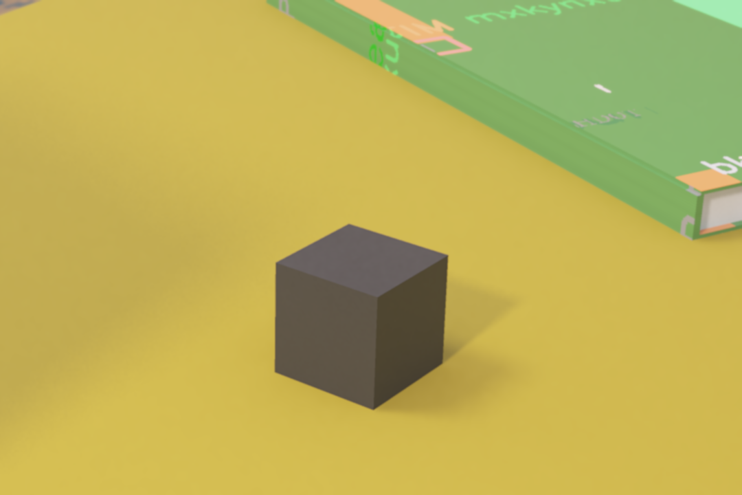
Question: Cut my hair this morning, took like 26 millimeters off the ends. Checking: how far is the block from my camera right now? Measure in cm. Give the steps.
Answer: Physical size: about 3.2 cm
Edge pixels: (275, 312), (444, 321)
Size in the image = sqrt((444 - 275)^2 + (321 - 312)^2) = 169 px
Focal length: about 1740 px
Depth = focal length * physical size / size in the image = 1740 * 3.2 / 169 = 32.9 cm
